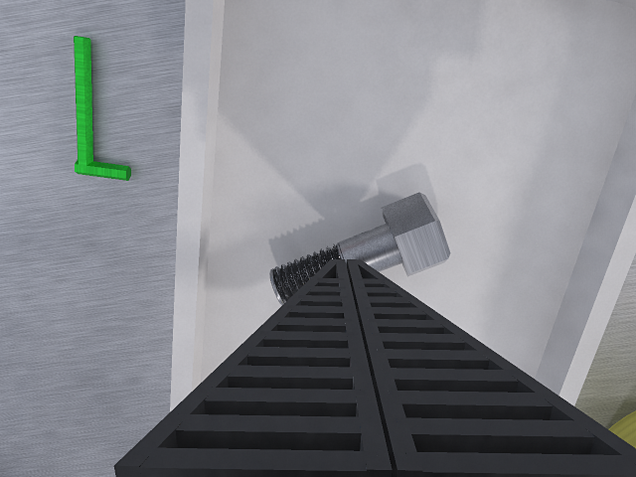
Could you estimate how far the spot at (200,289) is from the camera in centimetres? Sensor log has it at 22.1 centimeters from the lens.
No need to estimate: it's 22.1 cm.
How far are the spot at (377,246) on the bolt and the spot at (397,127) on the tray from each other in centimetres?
I get 5.8 cm.
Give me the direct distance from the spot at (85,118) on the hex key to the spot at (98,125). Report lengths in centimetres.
It comes to 0.8 cm.
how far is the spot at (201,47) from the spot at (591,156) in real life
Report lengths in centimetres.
It comes to 18.8 cm.
